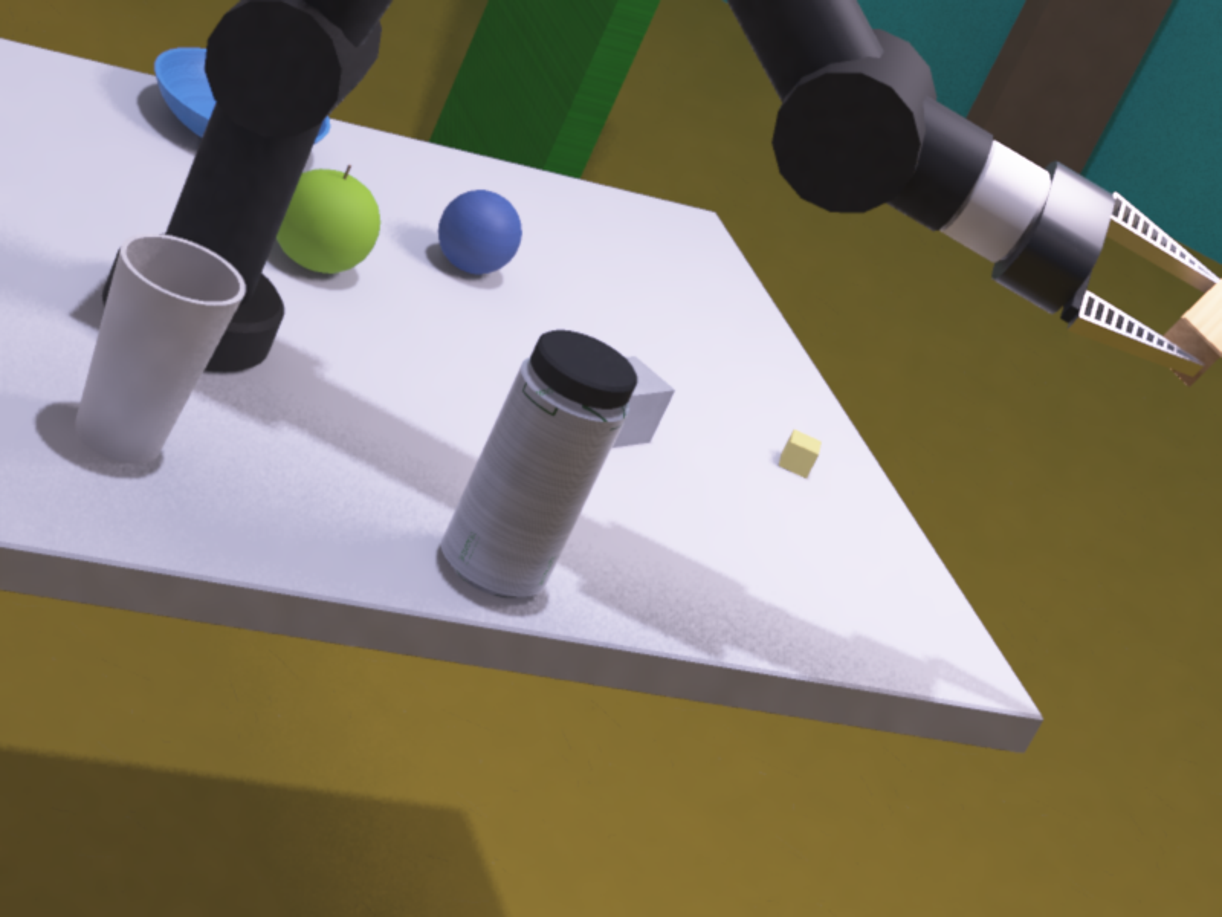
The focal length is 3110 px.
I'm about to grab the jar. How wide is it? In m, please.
0.06 m.
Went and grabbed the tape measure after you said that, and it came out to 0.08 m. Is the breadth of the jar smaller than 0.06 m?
Nope.
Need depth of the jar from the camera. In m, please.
2.15 m.
